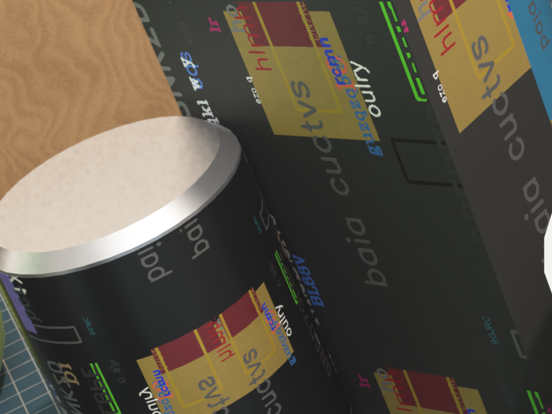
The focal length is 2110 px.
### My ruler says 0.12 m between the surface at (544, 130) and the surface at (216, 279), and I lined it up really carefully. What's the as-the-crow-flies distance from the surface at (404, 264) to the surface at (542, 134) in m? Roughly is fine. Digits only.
0.07

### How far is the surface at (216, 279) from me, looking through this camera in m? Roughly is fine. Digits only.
0.69

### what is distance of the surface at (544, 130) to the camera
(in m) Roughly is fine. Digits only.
0.7

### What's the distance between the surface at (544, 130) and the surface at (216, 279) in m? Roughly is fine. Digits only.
0.12

